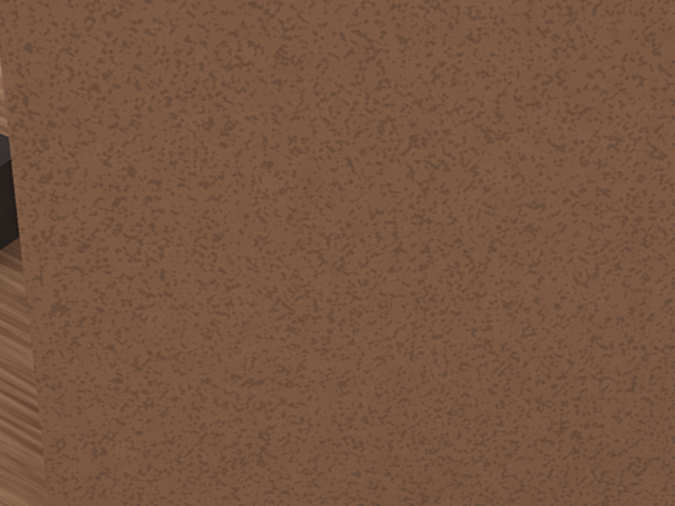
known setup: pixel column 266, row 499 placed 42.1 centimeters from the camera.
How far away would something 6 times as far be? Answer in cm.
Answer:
252.6 centimeters
